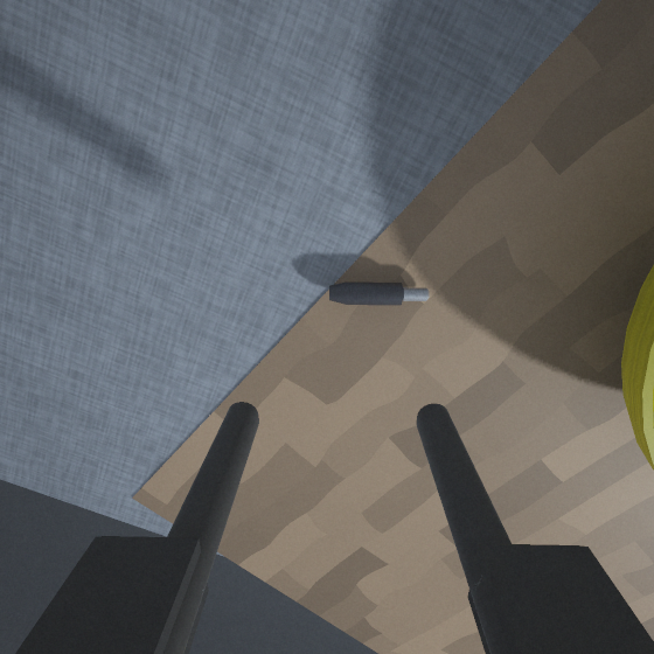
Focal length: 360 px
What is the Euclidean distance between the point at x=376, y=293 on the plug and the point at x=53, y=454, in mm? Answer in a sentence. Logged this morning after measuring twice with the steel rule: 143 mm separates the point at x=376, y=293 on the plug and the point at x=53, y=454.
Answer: It comes to 143 mm.
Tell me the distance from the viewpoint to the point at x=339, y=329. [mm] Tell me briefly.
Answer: 120 mm.
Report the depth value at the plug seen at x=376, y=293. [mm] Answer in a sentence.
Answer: It's 108 mm away.
